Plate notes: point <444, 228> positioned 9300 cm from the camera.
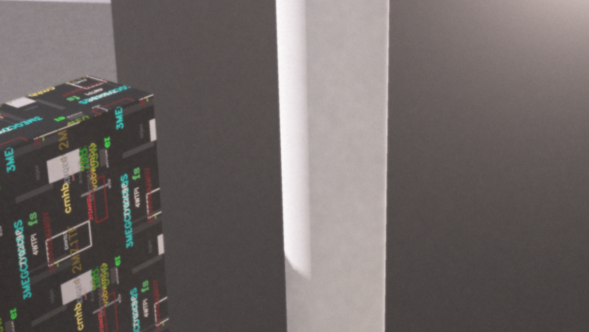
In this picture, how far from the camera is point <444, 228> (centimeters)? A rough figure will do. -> Roughly 105 cm. The 9300 cm figure must have the wrong number or unit.
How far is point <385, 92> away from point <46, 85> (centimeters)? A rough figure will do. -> 381 cm.
